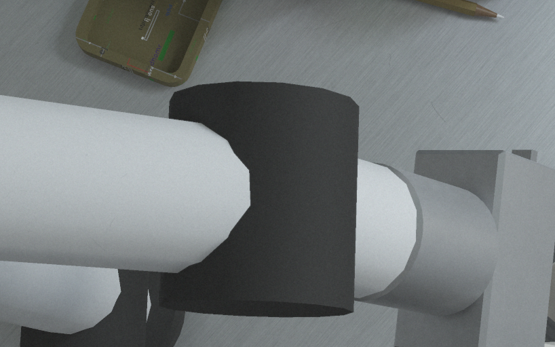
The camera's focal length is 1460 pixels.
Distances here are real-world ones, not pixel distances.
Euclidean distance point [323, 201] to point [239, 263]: 4 centimeters
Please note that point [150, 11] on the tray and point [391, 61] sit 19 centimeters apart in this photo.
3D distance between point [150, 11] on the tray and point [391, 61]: 19 centimeters
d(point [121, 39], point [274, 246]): 58 centimeters
